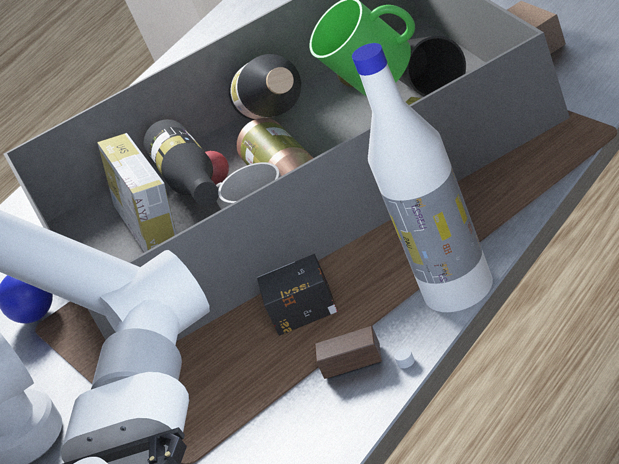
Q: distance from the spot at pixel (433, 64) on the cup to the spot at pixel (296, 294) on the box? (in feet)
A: ~1.5 ft
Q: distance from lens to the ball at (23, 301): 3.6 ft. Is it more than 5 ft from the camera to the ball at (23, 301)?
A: Nope
